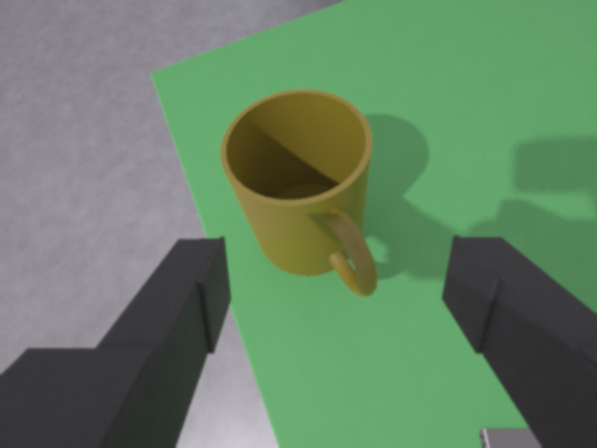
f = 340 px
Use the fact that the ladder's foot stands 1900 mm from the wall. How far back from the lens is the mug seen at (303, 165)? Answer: It's 242 mm away.
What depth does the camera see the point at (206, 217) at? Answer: It's about 262 mm away.
